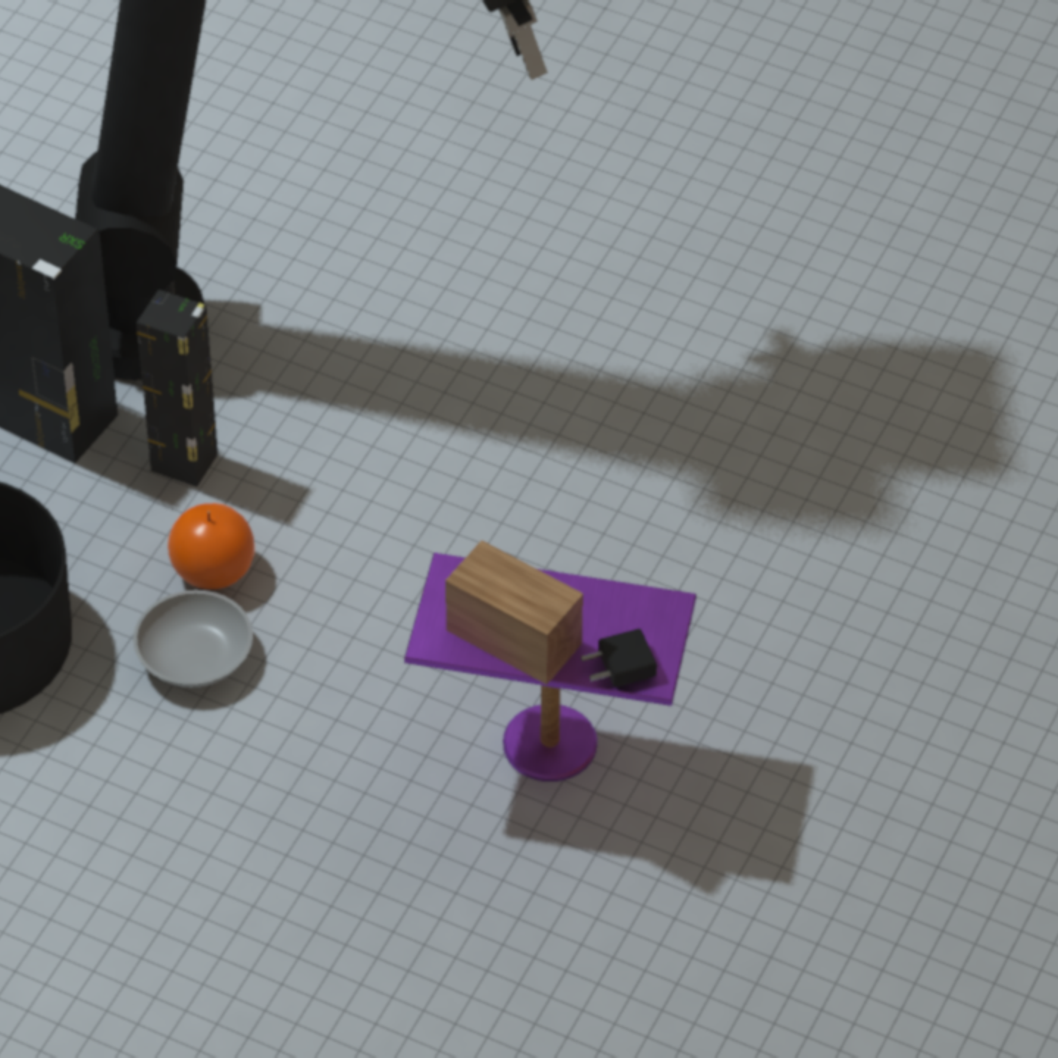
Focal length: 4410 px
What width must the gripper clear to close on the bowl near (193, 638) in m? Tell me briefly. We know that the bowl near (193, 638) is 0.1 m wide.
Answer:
I'll go with the given 0.1 m.
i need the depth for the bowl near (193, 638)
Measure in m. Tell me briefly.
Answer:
That's 3.76 m.
